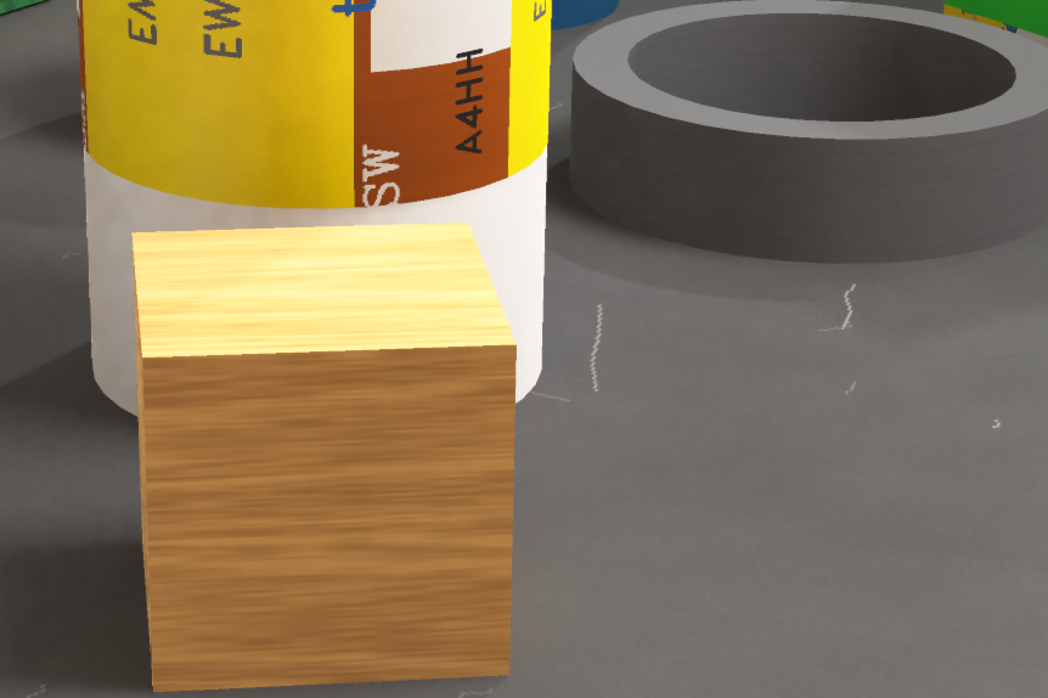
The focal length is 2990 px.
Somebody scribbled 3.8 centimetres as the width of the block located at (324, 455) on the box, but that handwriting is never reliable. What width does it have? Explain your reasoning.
Depth ≈ 38.7 cm
Edges: (140, 462), (513, 449)
Size in the image = √((513 − 140)² + (462 − 449)²) = 373 px
Actual size = depth × size in the image / focal length = 38.7 × 373 / 2990 = 4.8 cm
